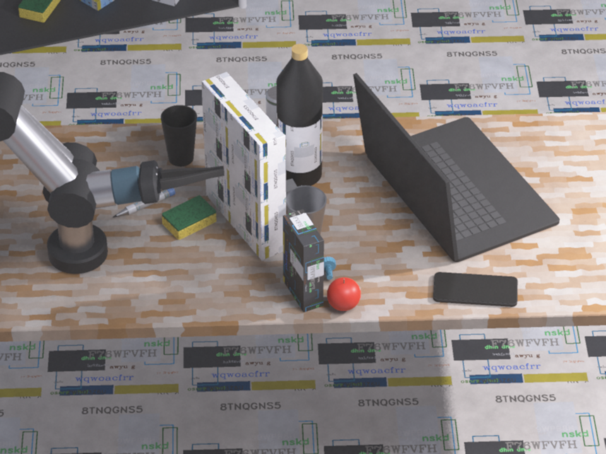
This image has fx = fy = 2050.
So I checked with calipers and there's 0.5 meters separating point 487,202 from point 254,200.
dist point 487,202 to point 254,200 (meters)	0.5
